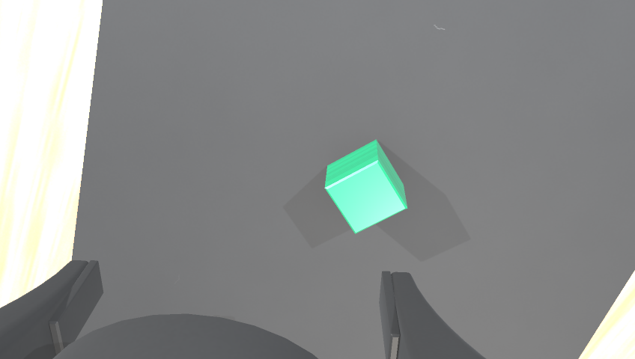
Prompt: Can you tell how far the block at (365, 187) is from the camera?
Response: 0.202 m

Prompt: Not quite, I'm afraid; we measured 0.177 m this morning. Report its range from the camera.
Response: 0.177 m

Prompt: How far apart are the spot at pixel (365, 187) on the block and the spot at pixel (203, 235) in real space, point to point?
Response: 0.069 m

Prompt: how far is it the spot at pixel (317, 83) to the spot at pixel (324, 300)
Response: 0.086 m

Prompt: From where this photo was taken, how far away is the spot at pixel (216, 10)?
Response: 0.176 m

